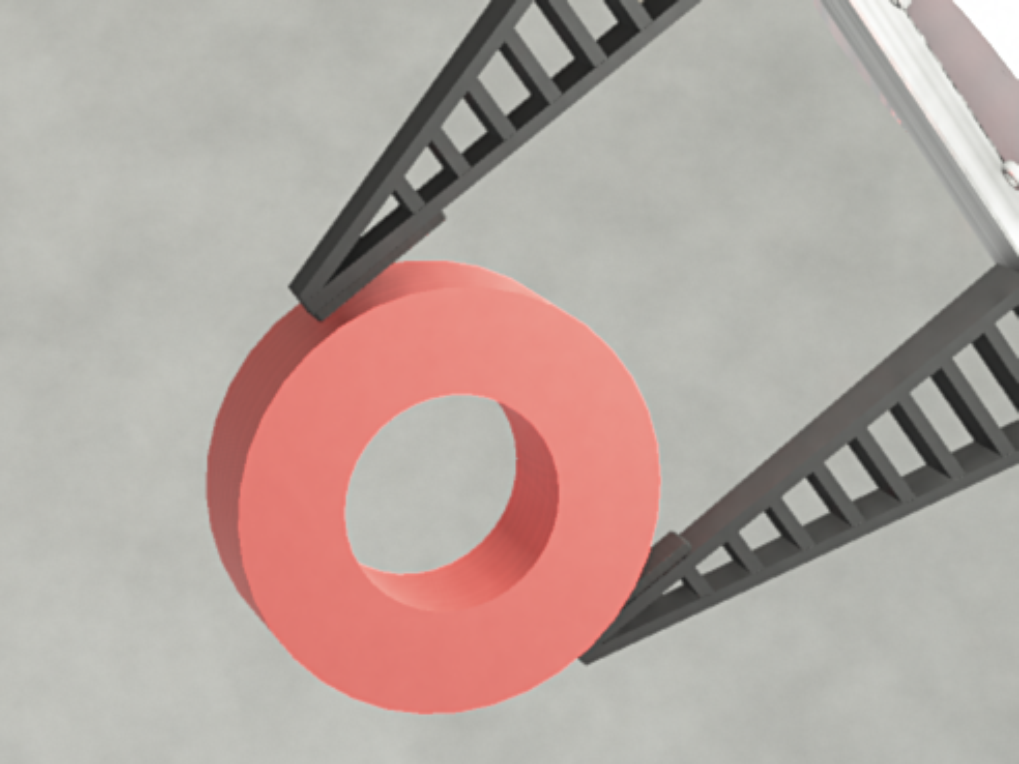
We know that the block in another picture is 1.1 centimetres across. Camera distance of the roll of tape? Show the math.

Actual size ≈ 6.5 cm
Edge pixels: (238, 369), (620, 607)
Apparent size = sqrt((620 - 238)^2 + (607 - 369)^2) = 450 px
Focal length ≈ 3340 px
Distance from the camera = focal length * actual size / apparent size = 3340 * 6.5 / 450 = 48.2 cm
